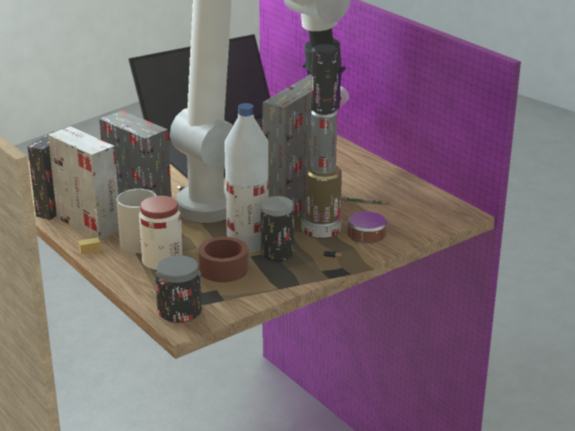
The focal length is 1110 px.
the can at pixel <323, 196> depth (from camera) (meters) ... 2.32
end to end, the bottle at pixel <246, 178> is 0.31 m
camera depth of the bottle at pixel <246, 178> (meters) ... 2.33
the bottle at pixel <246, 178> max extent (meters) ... 0.31
